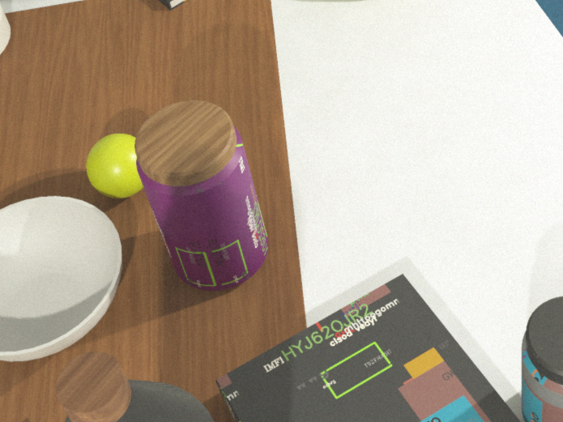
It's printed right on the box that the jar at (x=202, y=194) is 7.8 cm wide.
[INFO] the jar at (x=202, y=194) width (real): 7.8 cm
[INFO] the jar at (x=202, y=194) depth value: 78.8 cm
